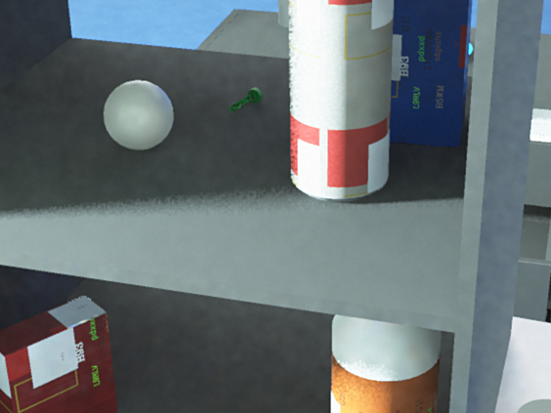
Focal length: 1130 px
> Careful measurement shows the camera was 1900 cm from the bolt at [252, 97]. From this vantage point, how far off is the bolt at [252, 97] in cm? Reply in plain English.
1900 cm can't be right. It looks like about 71.4 cm.
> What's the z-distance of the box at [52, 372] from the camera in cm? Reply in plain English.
Maybe 70.7 cm.
